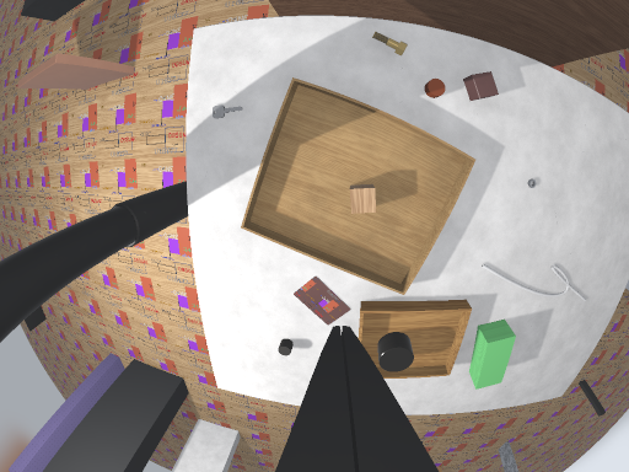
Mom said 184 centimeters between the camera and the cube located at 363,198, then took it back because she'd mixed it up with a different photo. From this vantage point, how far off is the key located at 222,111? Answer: 36 centimeters.
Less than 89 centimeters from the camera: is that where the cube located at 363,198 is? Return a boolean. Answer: True
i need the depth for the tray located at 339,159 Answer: 36 centimeters.
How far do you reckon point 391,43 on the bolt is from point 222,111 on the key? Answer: 26 centimeters.
